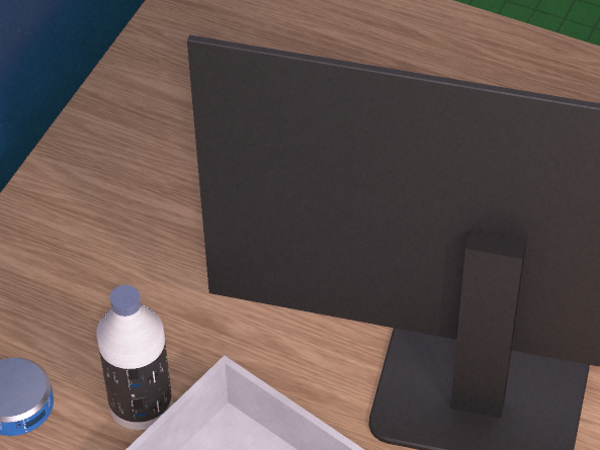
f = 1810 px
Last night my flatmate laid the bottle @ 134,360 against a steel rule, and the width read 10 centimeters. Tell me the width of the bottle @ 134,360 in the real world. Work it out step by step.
True span: about 10.0 cm (from the question)
There's nothing to calculate: the width is 10.0 cm.
